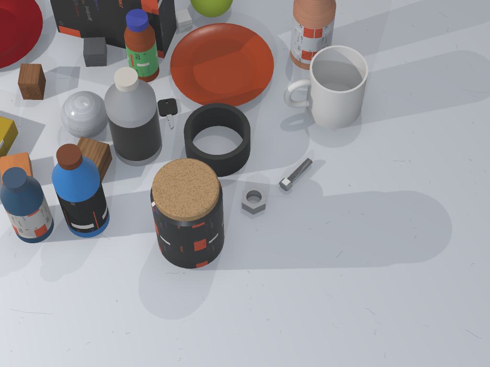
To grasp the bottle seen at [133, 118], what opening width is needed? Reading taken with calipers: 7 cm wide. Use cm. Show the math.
Physical size = 7.0 cm (from the question)
Answer: 7.0 cm
